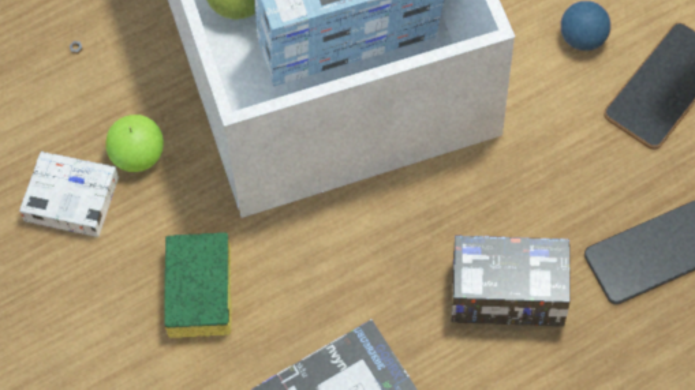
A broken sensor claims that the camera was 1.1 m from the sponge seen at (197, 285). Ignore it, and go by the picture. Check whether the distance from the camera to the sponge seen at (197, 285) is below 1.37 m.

No

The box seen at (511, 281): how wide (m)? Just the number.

0.12

